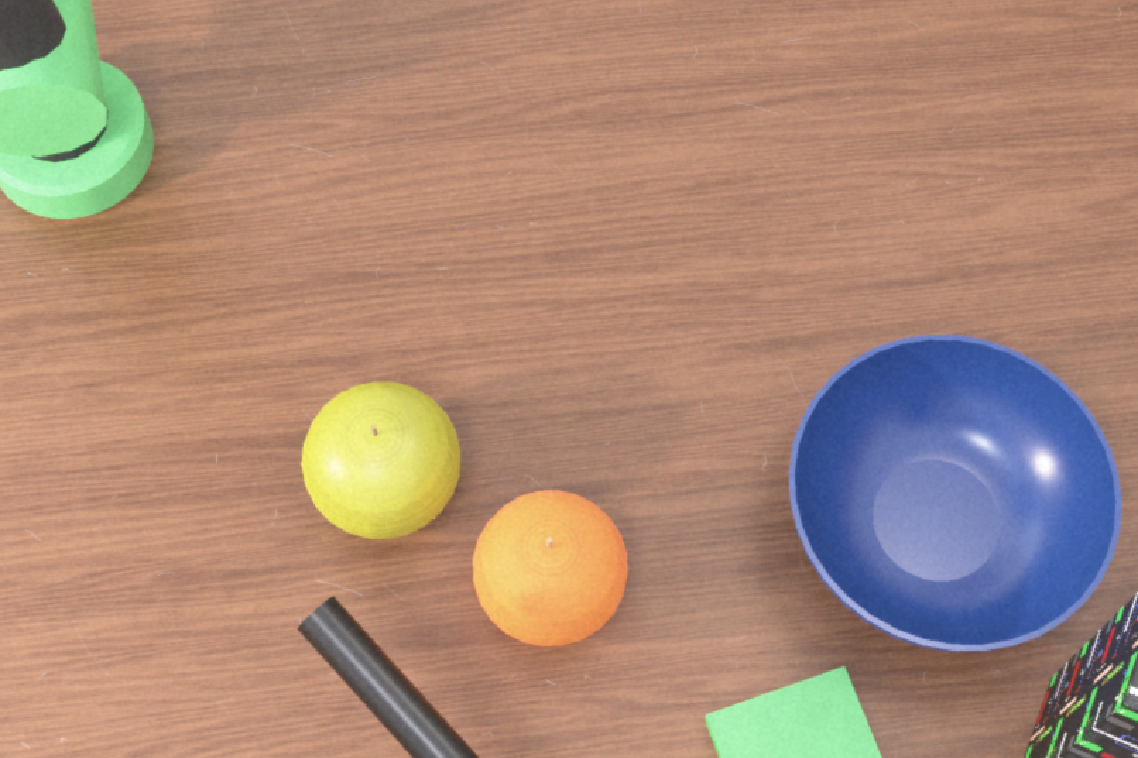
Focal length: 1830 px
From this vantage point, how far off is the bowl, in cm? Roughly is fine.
99
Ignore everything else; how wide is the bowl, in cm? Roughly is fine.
17
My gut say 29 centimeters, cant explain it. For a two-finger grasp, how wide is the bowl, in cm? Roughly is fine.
17
